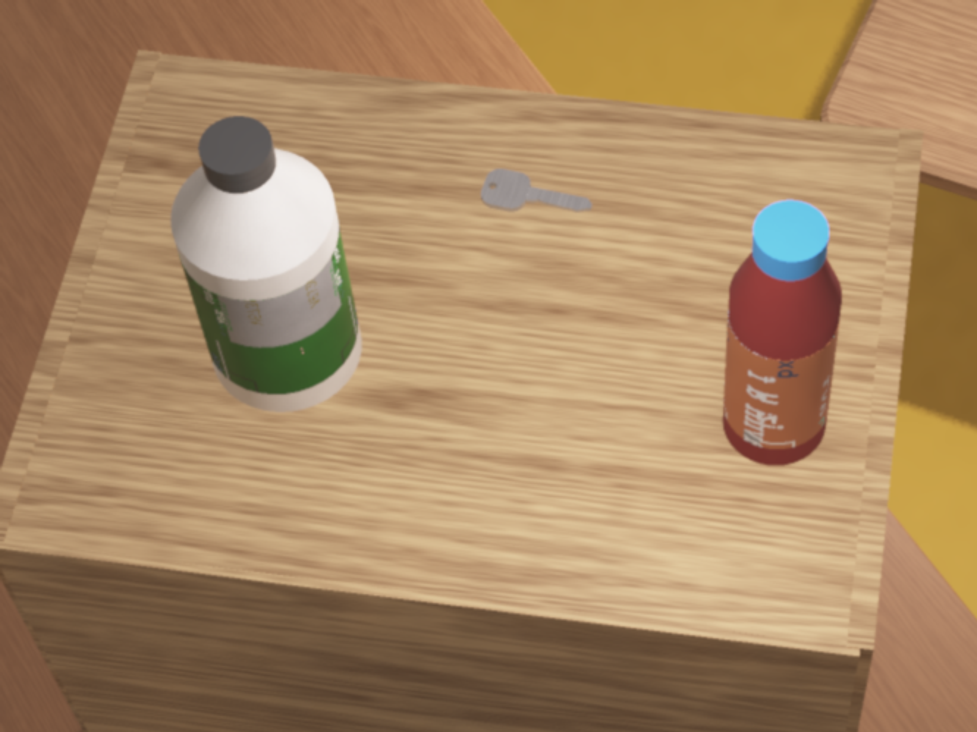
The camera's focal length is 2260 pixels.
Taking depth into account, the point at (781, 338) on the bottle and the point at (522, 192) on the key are 8.4 inches apart.
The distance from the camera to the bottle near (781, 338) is 36.1 inches.
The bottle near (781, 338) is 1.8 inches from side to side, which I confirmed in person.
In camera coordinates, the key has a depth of 43.5 inches.
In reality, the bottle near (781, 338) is 1.8 inches wide.
